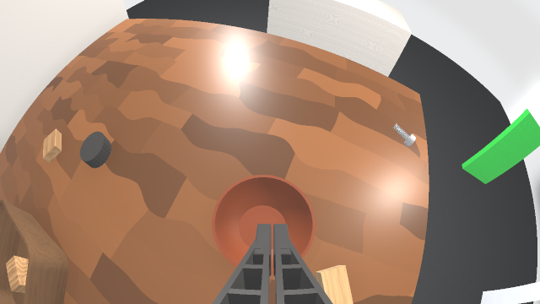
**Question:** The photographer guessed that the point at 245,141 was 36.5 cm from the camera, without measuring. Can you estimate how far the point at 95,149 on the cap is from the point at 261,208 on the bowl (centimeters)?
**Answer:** 26.3 cm

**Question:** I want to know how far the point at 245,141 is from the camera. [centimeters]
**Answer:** 27.6 cm

